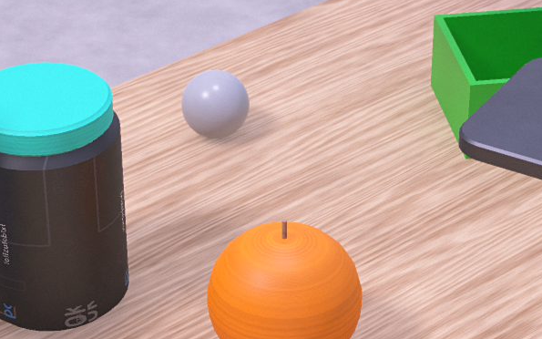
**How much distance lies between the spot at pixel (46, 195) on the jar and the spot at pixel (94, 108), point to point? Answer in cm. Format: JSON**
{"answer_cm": 5}

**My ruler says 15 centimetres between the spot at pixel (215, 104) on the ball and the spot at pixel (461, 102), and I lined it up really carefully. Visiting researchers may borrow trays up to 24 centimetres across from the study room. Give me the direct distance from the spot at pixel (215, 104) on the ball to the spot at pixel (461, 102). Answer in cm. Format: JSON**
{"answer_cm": 15}

